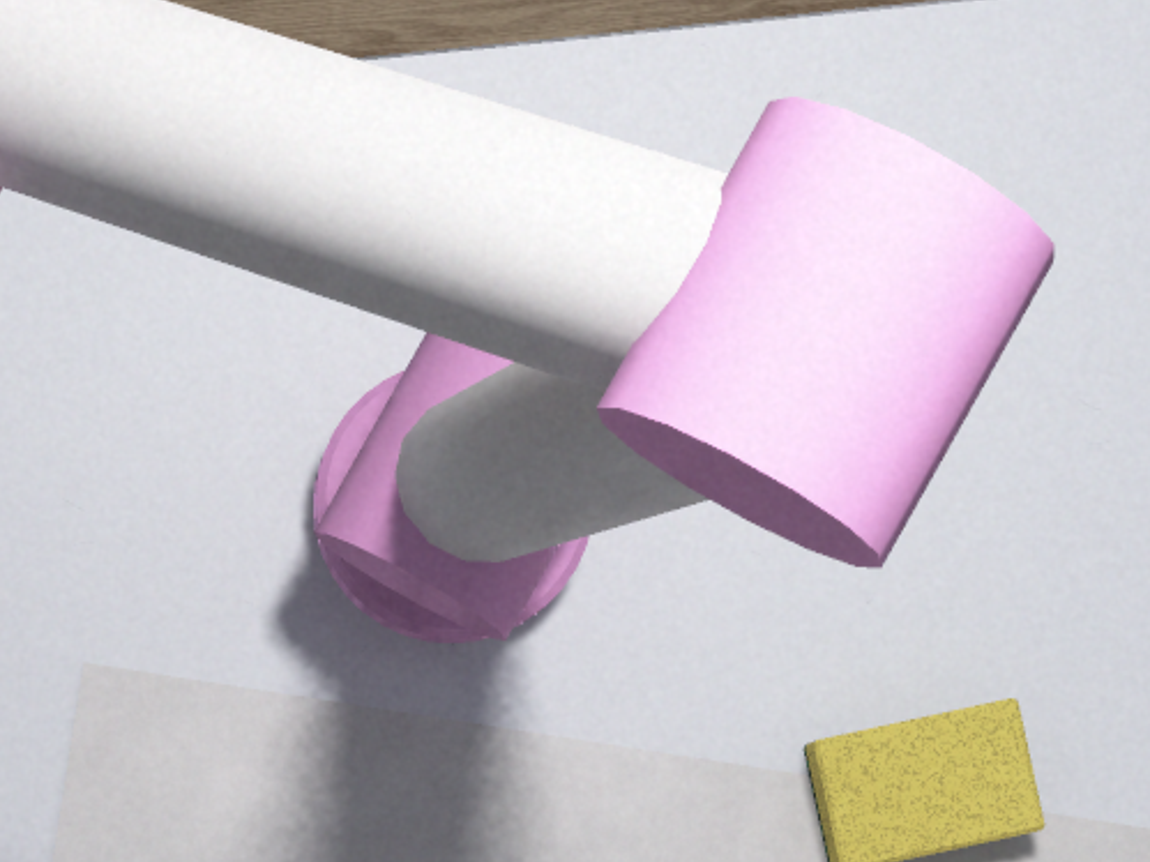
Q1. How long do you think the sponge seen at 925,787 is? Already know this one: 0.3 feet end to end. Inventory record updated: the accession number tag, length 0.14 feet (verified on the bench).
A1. Based on your figure, 0.3 feet.

